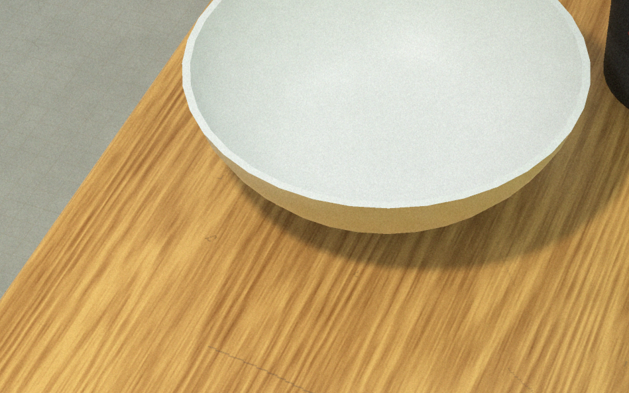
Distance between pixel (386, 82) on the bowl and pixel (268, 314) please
12.8 cm

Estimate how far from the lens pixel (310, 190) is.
68 cm

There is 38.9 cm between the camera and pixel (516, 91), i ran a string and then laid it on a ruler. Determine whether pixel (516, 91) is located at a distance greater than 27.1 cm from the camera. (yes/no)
Yes

